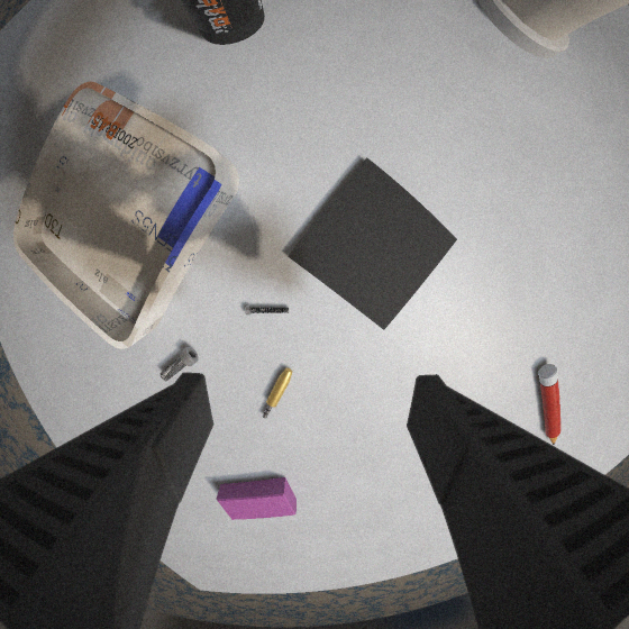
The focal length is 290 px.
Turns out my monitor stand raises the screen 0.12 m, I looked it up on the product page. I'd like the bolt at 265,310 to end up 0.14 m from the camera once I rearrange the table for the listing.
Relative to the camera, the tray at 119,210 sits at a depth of 0.155 m.
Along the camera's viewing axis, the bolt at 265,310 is 0.176 m out.
